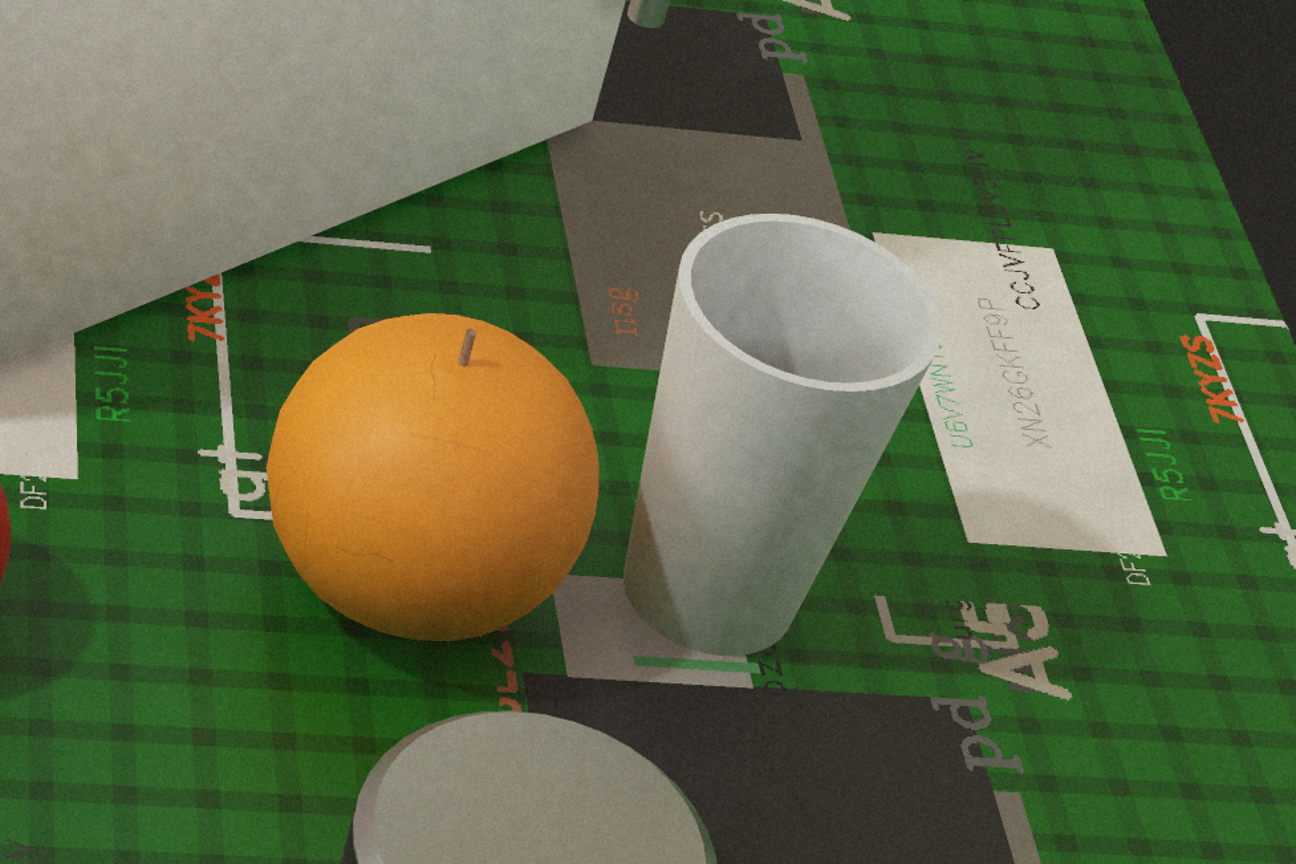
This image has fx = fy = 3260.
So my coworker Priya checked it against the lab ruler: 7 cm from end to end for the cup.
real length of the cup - 7 cm
